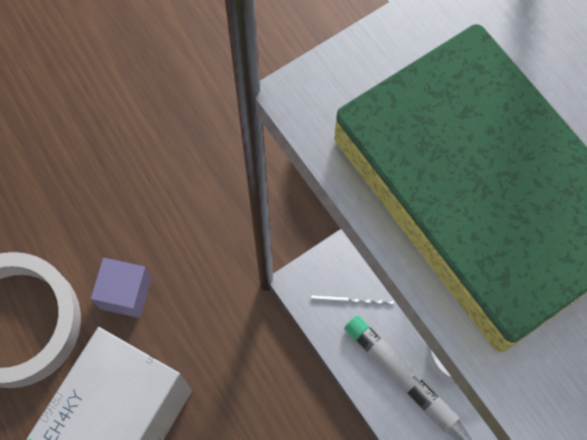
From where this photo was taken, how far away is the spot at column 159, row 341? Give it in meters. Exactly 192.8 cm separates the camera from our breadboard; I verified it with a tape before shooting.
0.665
